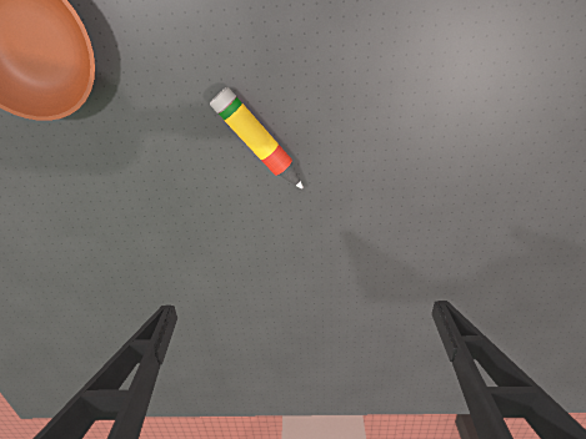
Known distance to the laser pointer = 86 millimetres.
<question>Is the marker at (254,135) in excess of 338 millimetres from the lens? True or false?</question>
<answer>False</answer>
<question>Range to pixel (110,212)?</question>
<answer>Approx. 340 millimetres</answer>
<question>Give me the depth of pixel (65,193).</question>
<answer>Approx. 330 millimetres</answer>
